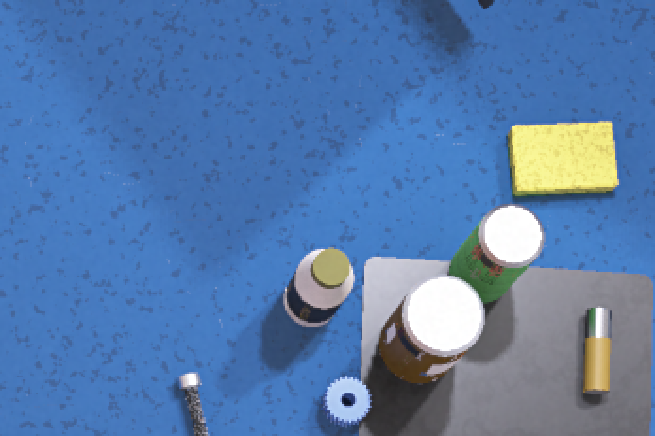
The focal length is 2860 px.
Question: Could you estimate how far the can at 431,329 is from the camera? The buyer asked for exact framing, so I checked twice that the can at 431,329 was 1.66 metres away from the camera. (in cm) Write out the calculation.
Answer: Depth ≈ 166.0 cm (given)
No estimate is needed, so the answer is 166.0 cm.
